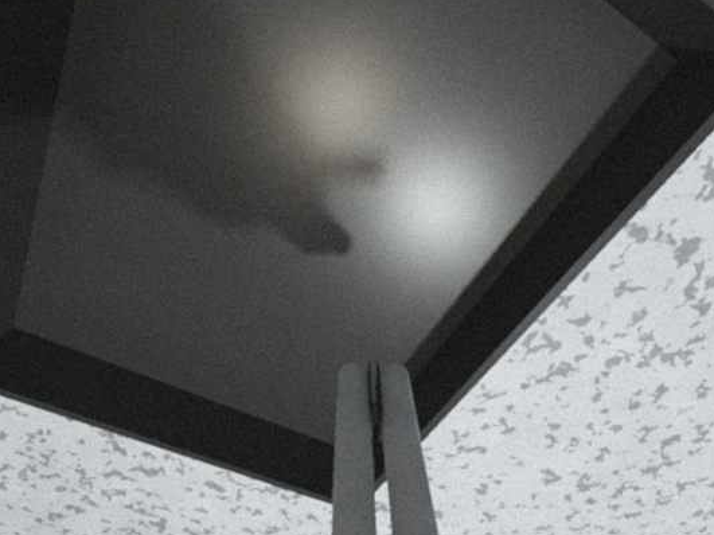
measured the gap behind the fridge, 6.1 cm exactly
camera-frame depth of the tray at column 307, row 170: 19 cm
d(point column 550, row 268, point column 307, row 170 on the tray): 13 cm
